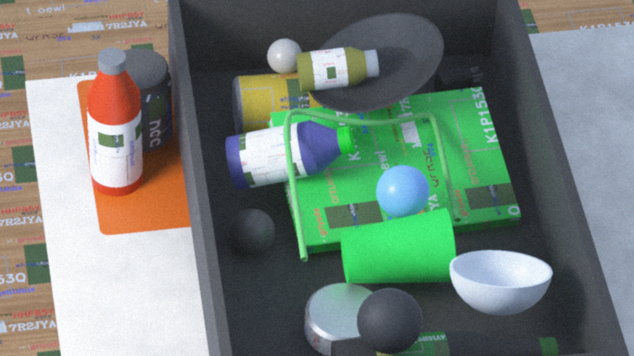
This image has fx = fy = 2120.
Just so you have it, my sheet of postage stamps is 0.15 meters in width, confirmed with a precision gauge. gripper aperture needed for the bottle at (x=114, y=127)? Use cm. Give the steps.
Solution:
Depth ≈ 230.9 cm
Edges: (88, 122), (141, 120)
Apparent size = √((141 − 88)² + (122 − 120)²) = 53 px
Physical size = depth × apparent size / focal length = 230.9 × 53 / 2120 = 5.8 cm
